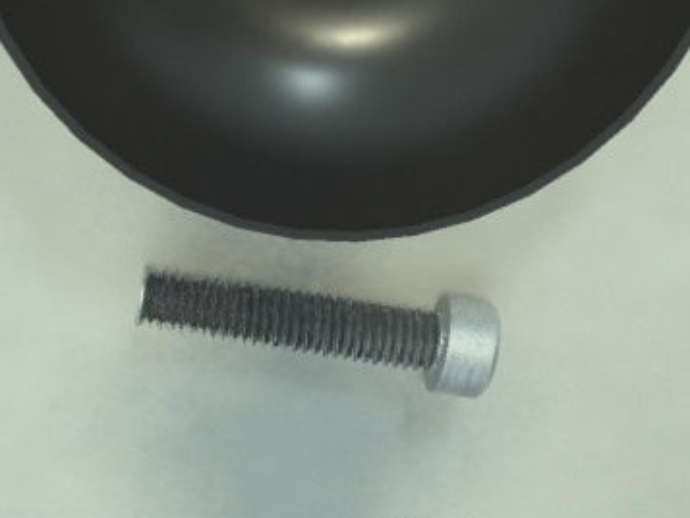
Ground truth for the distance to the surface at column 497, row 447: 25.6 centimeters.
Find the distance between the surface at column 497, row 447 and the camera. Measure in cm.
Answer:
25.6
